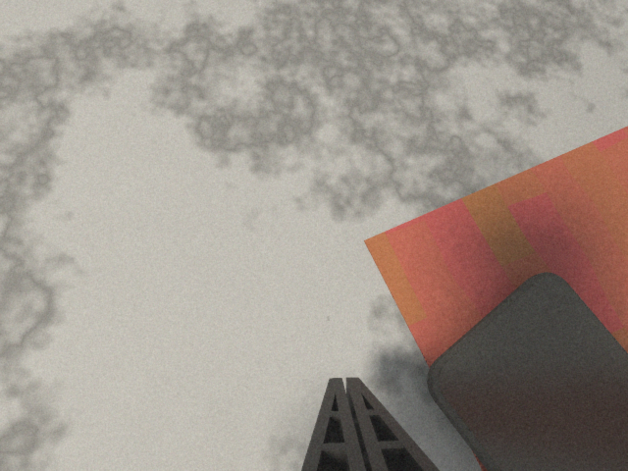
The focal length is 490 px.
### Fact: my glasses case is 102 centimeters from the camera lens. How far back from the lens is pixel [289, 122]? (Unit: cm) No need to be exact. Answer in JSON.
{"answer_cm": 21}

